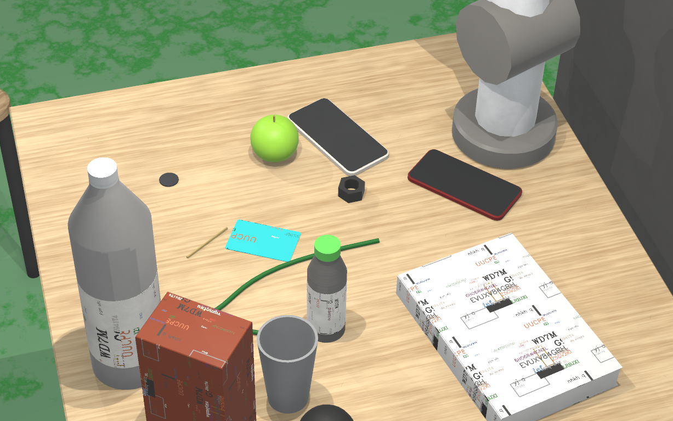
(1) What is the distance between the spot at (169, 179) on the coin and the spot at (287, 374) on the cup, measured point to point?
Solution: Around 43 centimetres, point to point.
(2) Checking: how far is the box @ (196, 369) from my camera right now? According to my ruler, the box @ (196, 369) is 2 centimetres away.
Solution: 2 centimetres can't be right. It looks like about 141 centimetres.
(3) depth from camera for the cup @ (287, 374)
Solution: About 151 centimetres from the camera.
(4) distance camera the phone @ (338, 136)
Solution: Depth: 189 centimetres.
